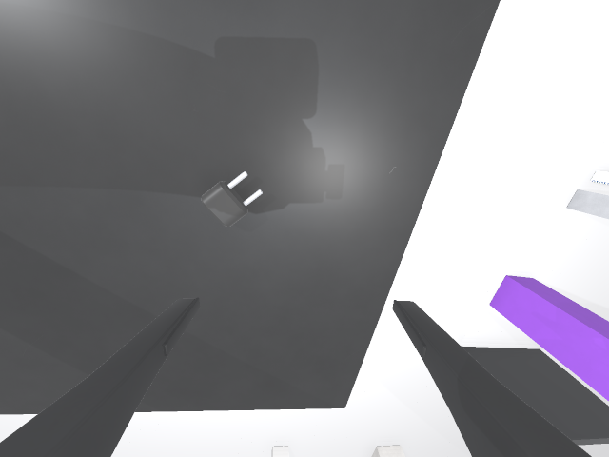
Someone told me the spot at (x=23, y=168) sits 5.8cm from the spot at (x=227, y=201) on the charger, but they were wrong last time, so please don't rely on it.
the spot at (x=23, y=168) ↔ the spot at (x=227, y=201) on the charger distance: 15.6cm
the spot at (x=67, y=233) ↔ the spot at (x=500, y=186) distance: 134.7cm
